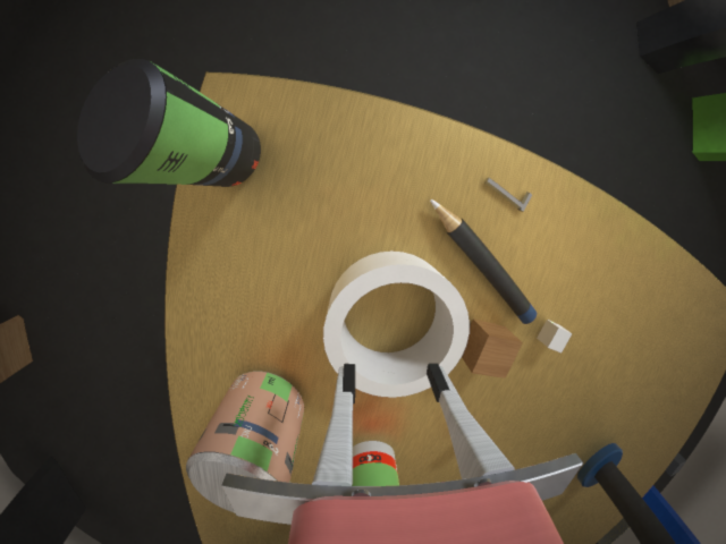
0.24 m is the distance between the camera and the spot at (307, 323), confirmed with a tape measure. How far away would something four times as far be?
0.96 m

